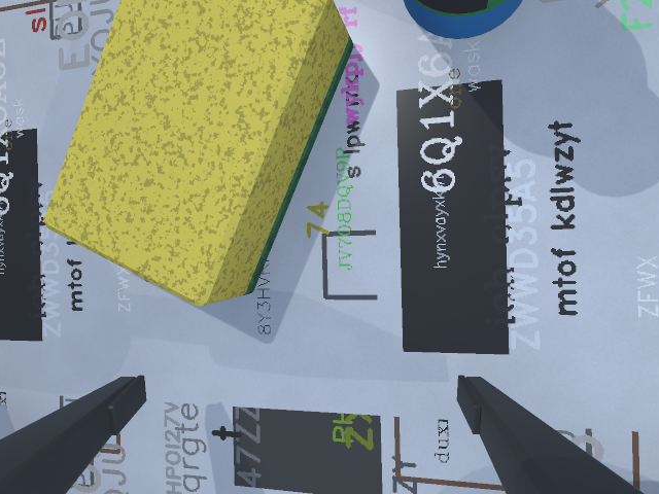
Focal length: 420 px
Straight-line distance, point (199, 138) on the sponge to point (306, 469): 0.126m.
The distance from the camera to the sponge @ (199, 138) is 0.133m.
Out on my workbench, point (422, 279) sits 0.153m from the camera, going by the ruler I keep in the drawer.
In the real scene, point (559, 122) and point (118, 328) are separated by 0.192m, point to point.
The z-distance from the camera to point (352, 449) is 0.161m.
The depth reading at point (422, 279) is 0.153m.
